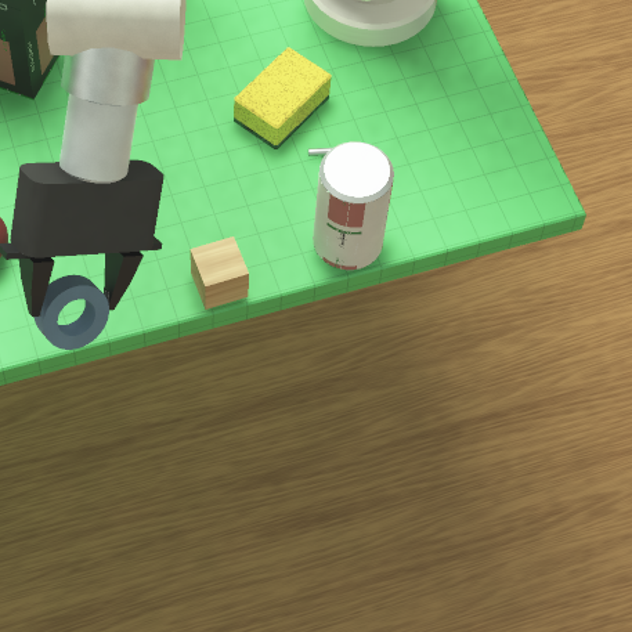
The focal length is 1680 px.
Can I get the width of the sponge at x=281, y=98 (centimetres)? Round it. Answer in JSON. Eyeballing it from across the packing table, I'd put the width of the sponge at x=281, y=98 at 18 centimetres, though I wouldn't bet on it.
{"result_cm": 6}
